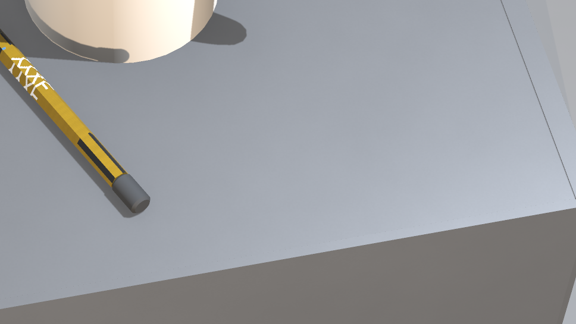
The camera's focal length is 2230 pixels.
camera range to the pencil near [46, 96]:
82.3 cm
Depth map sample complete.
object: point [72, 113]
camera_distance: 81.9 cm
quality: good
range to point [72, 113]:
81.9 cm
